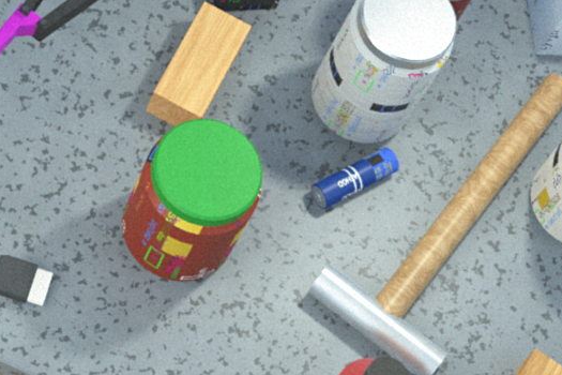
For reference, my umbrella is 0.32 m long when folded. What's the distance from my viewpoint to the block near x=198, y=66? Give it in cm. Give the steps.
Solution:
True span ≈ 9.9 cm
Edge pixels: (168, 123), (227, 14)
Span in the image = √((227 − 168)² + (123 − 14)²) = 124 px
Focal length ≈ 2330 px
Distance from the camera = focal length × true span / span in the image = 2330 × 9.9 / 124 = 186.0 cm
